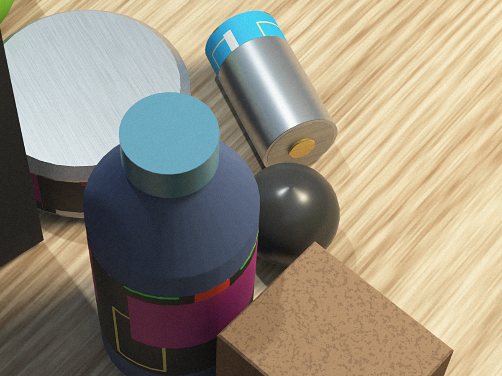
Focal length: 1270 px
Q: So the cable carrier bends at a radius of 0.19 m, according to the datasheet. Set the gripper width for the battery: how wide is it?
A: 0.033 m
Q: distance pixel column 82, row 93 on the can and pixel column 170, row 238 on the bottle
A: 0.128 m
